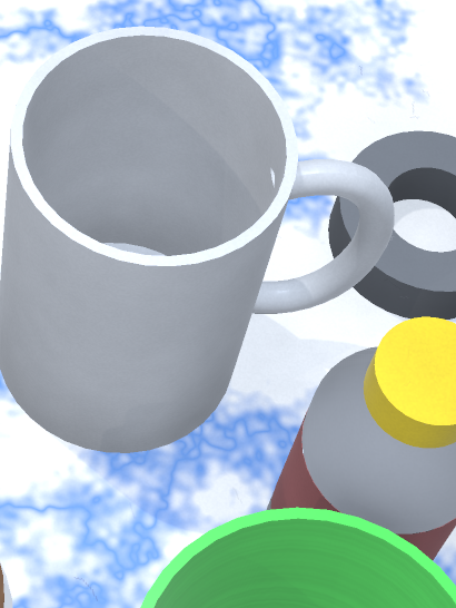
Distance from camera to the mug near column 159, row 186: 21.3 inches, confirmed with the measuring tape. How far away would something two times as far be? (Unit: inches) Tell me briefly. It works out to 42.6 inches.
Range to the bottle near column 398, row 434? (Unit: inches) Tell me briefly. It's 17.5 inches away.
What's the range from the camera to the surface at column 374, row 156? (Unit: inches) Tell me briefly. It's 23 inches away.
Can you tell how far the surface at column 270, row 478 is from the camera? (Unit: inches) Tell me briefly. Depth: 21.4 inches.
